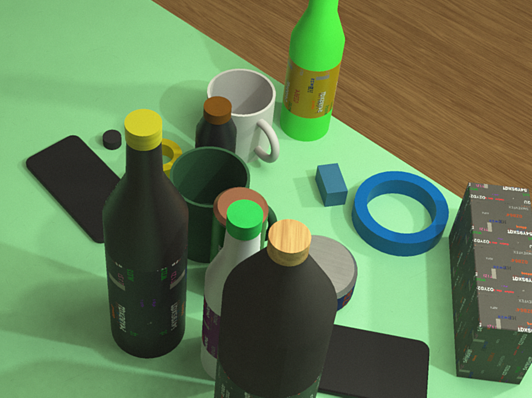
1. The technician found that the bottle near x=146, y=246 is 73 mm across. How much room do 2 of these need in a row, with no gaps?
146 mm.
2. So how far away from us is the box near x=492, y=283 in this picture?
919 mm.
